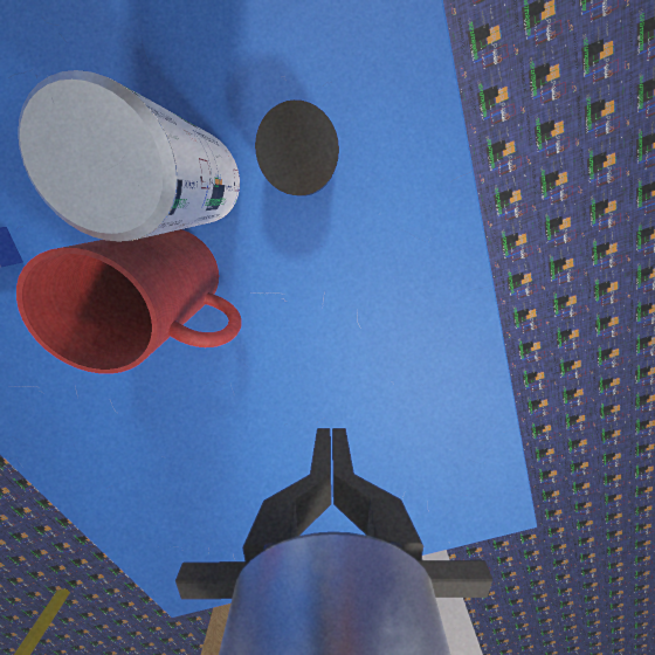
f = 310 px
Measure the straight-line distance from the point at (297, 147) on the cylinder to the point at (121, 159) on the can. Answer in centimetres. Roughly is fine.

Roughly 11 centimetres.

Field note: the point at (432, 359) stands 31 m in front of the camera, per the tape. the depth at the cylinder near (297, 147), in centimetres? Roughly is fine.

Roughly 20 centimetres.

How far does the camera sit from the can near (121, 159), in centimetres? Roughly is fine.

Roughly 13 centimetres.

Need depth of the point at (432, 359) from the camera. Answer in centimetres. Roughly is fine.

Roughly 31 centimetres. The 31 m figure must have the wrong number or unit.

